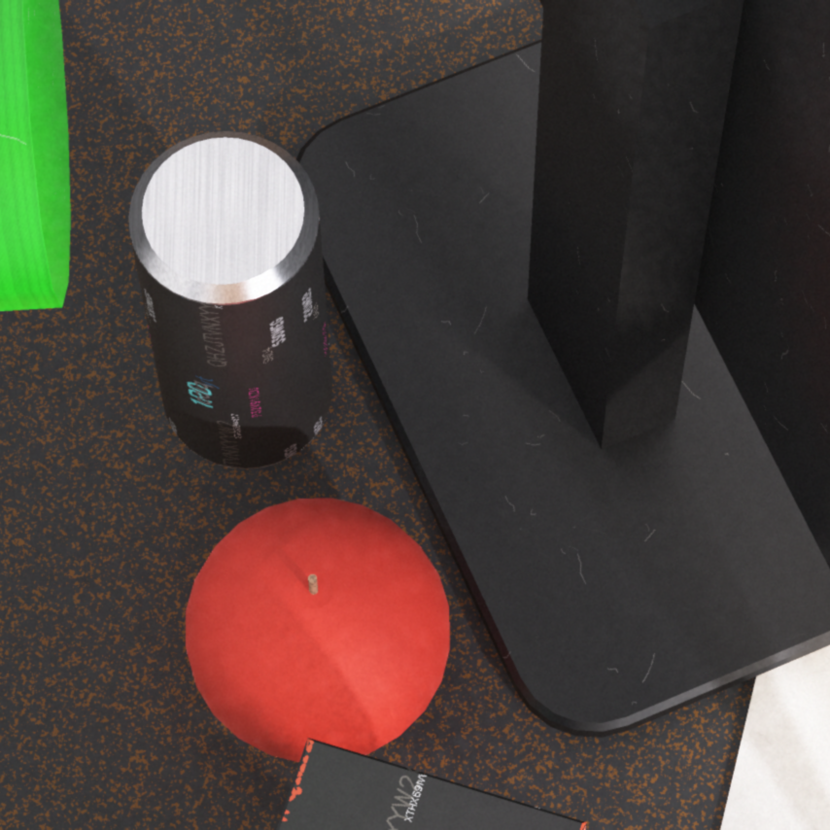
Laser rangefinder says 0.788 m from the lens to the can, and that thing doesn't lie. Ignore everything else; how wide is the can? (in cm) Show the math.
Depth ≈ 78.8 cm (from the question)
Edge pixels: (144, 307), (325, 293)
Size in the image = √((325 - 144)² + (307 - 293)²) = 182 px
Focal length ≈ 3510 px
Actual size = depth · size in the image / focal length = 78.8 · 182 / 3510 = 4.1 cm
